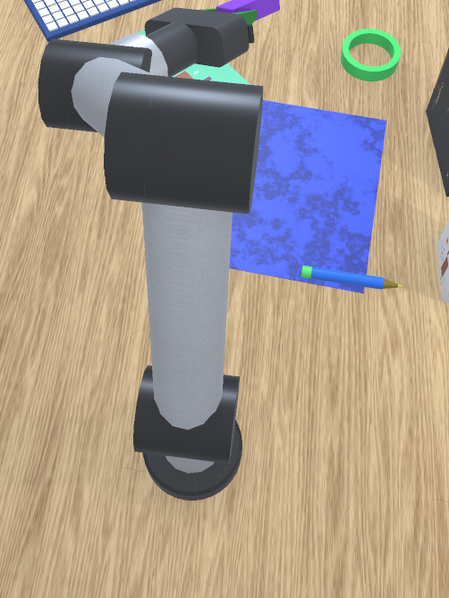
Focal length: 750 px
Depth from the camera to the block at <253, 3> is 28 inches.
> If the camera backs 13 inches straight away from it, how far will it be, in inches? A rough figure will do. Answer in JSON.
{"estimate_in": 41}
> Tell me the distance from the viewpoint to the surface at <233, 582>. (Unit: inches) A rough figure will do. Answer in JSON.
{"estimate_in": 28}
